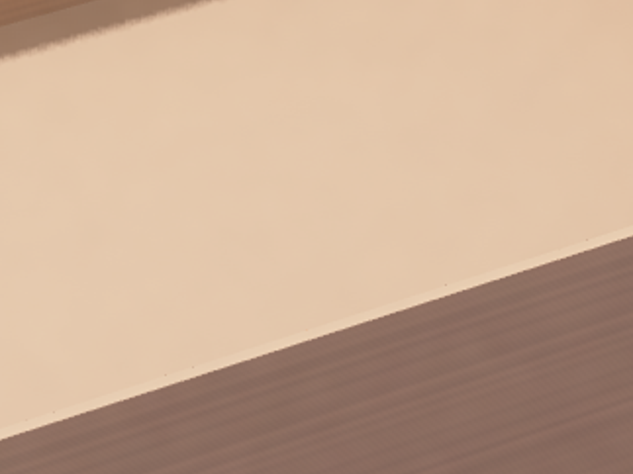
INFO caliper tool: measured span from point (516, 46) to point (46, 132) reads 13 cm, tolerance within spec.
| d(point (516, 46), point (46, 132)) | 13 cm |
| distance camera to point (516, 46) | 123 cm |
